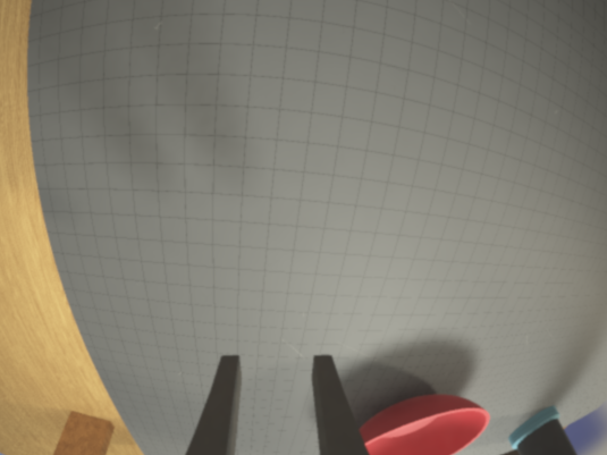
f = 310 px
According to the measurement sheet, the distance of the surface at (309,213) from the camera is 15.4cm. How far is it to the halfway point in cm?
That would be 7.7cm.
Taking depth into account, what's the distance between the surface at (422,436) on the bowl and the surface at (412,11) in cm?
The distance from the surface at (422,436) on the bowl to the surface at (412,11) is 37cm.
